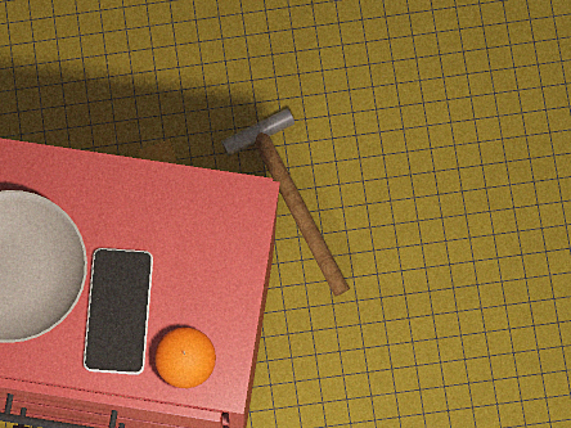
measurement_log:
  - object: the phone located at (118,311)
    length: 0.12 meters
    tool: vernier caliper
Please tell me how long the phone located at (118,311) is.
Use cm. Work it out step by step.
Actual size ~ 12.0 cm, as given
There's nothing to calculate: the length is 12.0 cm.
